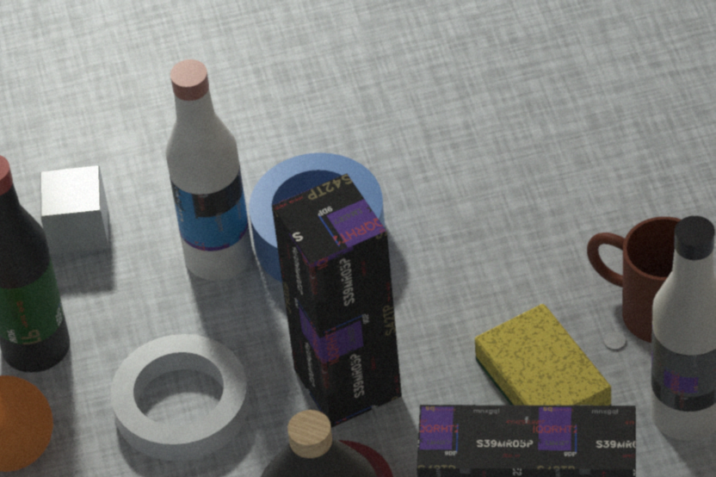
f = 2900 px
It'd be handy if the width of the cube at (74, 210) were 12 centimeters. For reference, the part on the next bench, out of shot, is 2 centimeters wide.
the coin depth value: 243 centimeters
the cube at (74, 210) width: 6 centimeters
